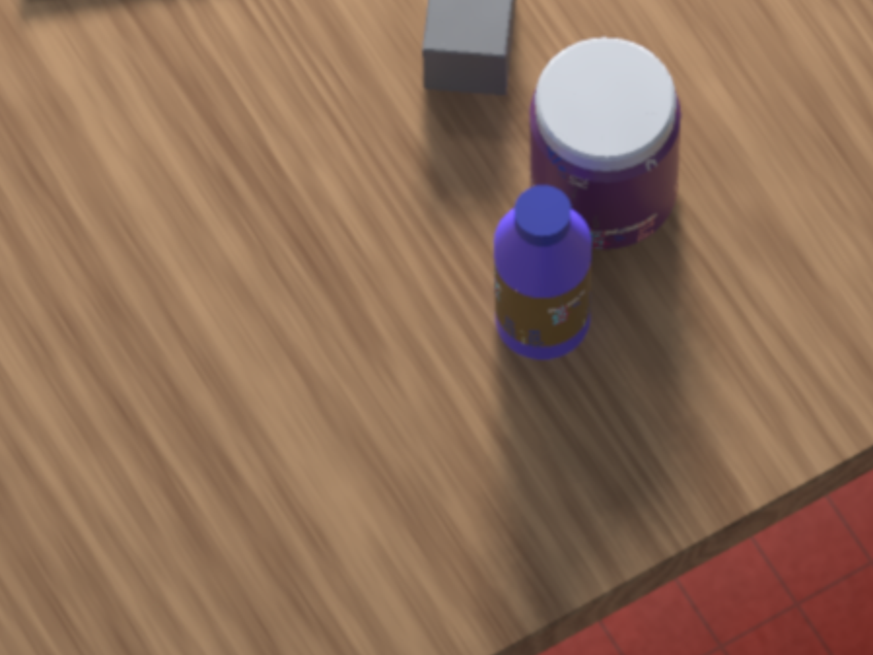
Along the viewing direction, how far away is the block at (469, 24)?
3.58 meters
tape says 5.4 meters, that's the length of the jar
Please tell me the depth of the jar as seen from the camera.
3.48 meters
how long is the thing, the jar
Roughly 0.12 meters. The 5.4 meters figure must have the wrong number or unit.
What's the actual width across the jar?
0.08 meters
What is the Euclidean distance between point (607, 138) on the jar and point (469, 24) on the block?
0.14 meters
